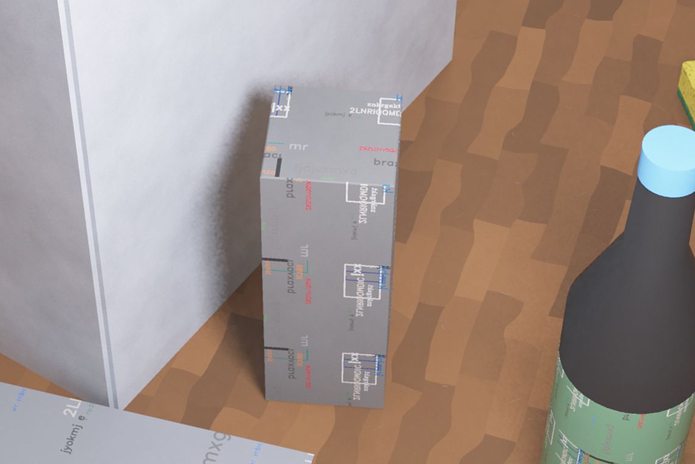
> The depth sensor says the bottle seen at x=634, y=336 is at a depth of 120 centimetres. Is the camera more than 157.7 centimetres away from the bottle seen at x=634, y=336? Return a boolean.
false
